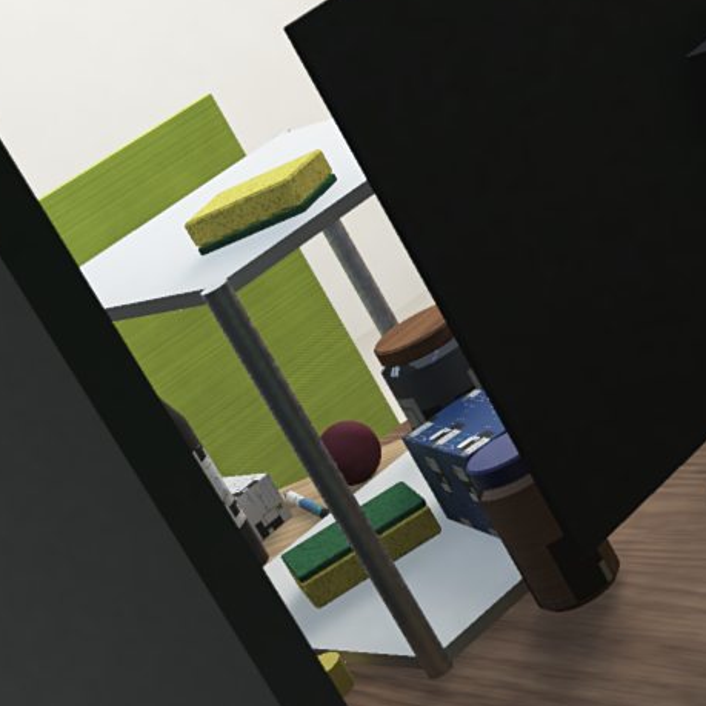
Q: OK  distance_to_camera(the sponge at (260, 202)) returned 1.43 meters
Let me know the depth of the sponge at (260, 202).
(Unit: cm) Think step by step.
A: Distance from the camera = 143.0 cm (your figure)
There's nothing to calculate: the depth is 143.0 cm.
